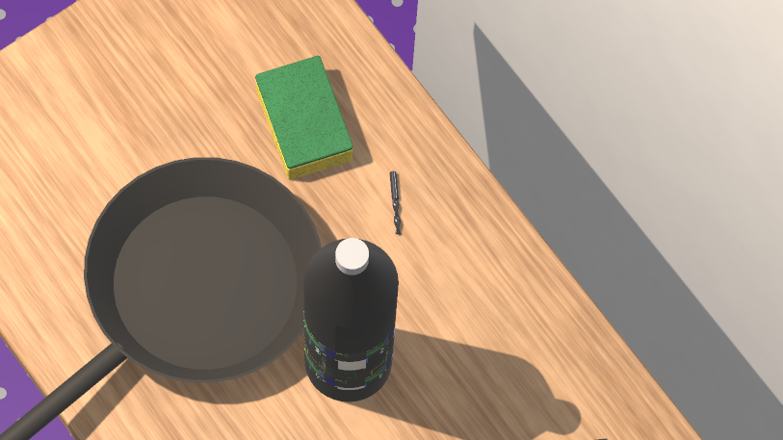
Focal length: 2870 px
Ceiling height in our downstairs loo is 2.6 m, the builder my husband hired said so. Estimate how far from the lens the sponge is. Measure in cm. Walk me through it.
Actual span ≈ 11.4 cm
Edge pixels: (285, 65), (322, 169)
Apparent span = √((322 − 285)² + (169 − 65)²) = 110 px
Distance from the camera = focal length × actual span ÷ apparent span = 2870 × 11.4 ÷ 110 = 297.4 cm
